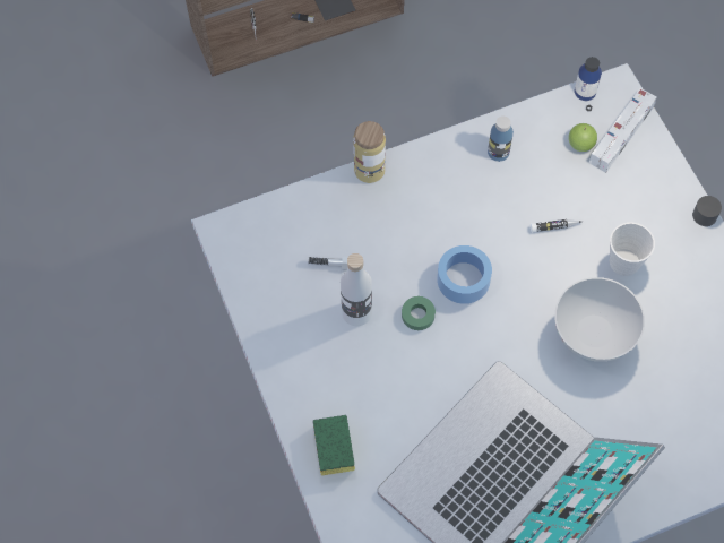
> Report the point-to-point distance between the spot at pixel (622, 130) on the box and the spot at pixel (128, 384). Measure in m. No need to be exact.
1.5 m.
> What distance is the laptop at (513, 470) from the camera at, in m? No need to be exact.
2.4 m.
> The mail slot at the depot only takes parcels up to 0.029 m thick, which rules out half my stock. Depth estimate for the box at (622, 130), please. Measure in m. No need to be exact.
2.7 m.
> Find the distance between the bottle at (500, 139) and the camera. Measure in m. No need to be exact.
2.7 m.
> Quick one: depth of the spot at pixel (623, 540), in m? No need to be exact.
2.4 m.
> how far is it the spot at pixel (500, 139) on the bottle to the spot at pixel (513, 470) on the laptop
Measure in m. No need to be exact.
0.7 m.
